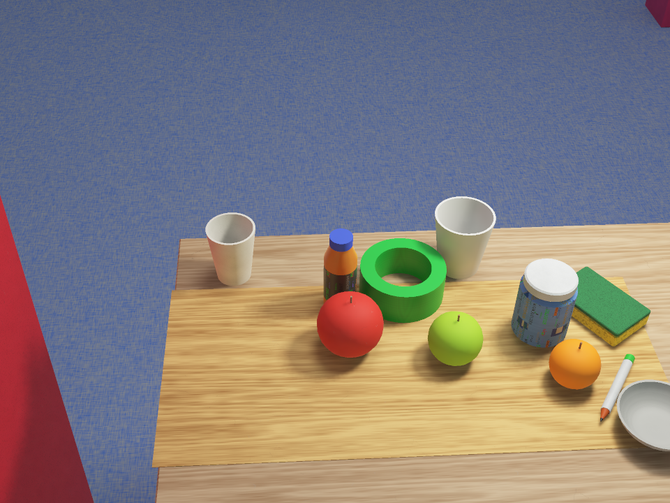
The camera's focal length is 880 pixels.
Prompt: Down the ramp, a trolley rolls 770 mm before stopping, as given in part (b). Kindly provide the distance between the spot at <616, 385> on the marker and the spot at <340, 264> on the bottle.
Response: 370 mm

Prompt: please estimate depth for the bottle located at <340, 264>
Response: 1110 mm

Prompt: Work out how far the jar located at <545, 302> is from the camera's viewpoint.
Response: 1072 mm

